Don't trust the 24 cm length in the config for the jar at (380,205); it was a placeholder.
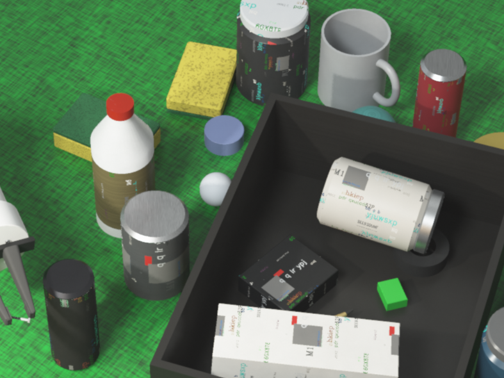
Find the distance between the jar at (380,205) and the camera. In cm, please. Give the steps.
True size ≈ 12.7 cm
Opposite edges: (324, 187), (435, 223)
Apparent size = √((435 - 324)² + (223 - 187)²) = 117 px
Focal length ≈ 1740 px
Depth = focal length · true size / apparent size = 1740 · 12.7 / 117 = 188.9 cm
